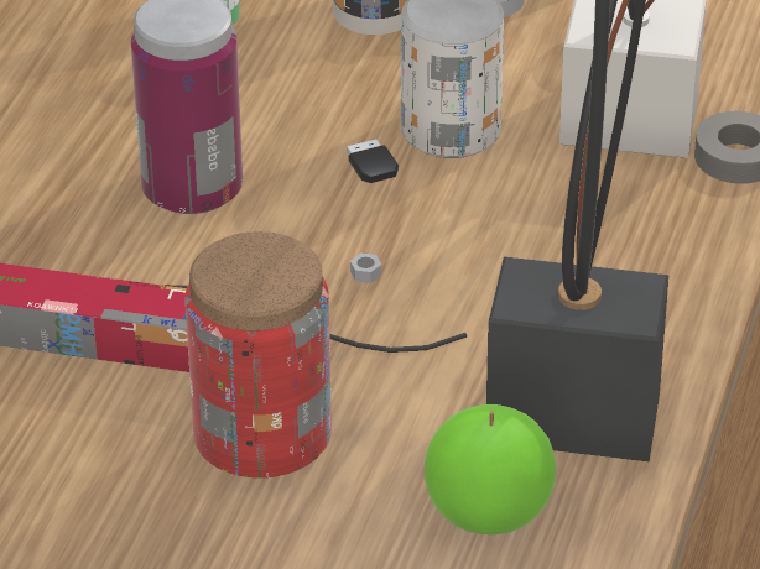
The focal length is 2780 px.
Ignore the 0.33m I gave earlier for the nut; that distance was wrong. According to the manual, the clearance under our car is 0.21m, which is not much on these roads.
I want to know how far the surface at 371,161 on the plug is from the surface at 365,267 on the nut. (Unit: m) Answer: ~0.11m
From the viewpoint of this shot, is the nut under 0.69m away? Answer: no
